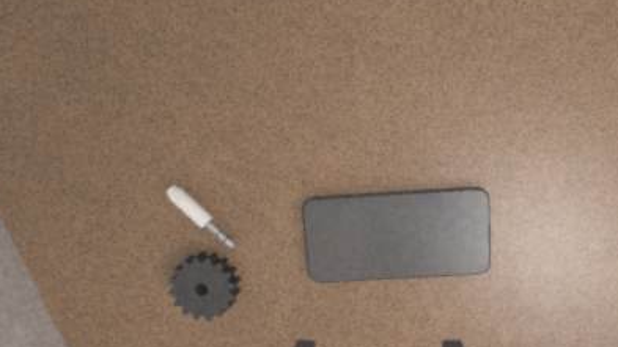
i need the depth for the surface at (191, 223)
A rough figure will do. Roughly 37 cm.
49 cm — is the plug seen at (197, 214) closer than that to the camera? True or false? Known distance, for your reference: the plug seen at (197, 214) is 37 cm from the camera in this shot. True.
